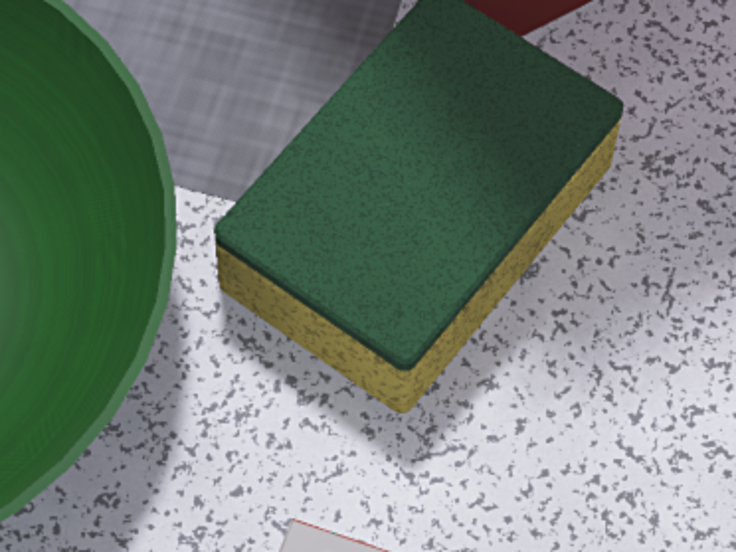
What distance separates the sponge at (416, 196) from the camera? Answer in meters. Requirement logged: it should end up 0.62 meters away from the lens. 0.608
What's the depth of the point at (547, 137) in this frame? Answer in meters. 0.617
